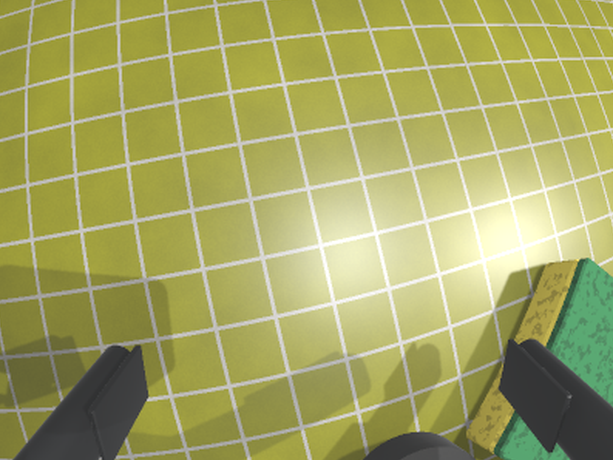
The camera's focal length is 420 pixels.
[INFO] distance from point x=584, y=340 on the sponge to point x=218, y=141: 169 mm
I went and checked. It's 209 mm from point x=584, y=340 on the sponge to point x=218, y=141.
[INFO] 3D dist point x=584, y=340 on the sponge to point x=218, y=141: 209 mm
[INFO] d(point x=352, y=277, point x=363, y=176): 50 mm
